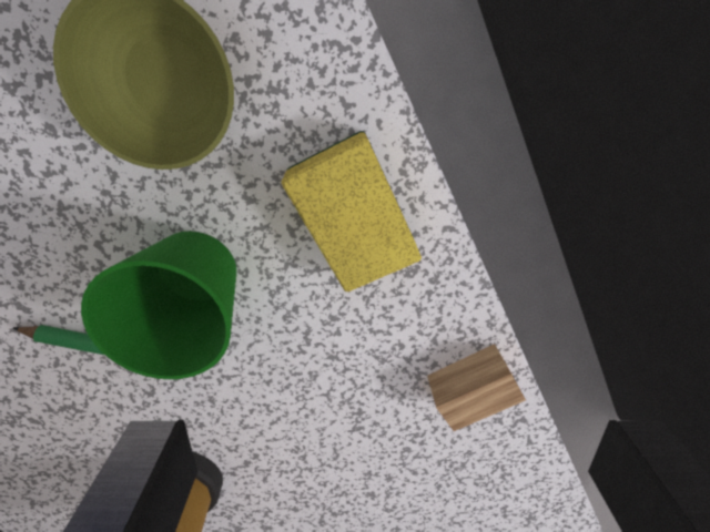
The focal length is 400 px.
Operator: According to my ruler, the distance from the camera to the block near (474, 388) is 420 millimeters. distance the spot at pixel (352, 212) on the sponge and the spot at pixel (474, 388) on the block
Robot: 230 millimeters
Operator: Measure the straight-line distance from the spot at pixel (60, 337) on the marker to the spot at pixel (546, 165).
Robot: 1347 millimeters
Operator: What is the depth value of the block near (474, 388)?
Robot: 420 millimeters
